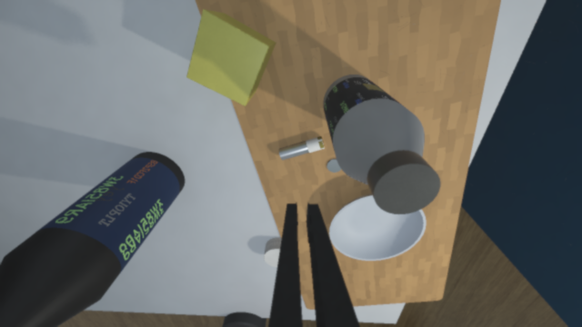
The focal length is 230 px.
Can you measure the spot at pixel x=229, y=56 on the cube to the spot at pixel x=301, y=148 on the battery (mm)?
115
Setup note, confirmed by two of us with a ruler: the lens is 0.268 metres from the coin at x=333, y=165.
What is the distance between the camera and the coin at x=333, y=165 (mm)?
268
